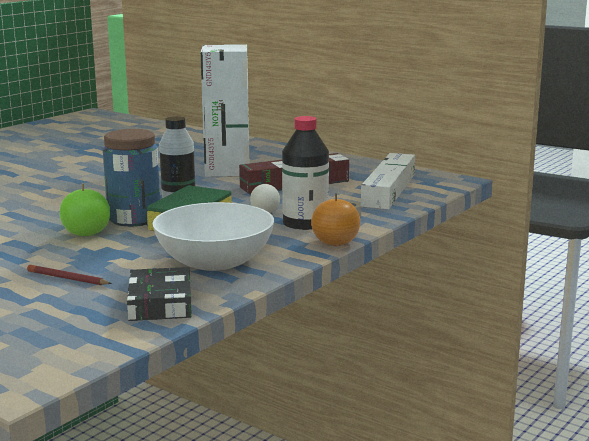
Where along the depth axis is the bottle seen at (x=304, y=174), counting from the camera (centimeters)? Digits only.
129.3
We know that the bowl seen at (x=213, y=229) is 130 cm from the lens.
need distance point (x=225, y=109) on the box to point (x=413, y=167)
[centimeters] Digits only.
33
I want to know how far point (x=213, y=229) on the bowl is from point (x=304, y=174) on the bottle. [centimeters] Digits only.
15
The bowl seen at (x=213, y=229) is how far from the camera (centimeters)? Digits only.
130
